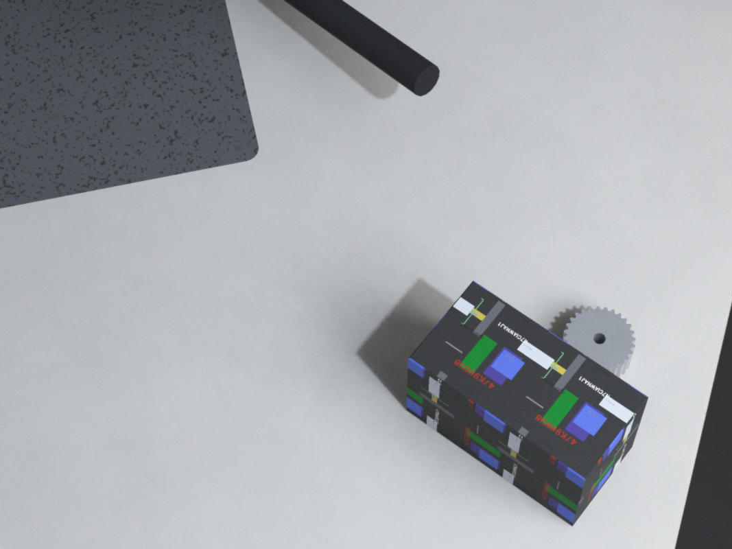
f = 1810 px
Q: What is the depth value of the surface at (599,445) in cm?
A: 99.6 cm
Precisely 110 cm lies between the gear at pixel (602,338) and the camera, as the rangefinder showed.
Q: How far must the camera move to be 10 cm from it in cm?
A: 100 cm
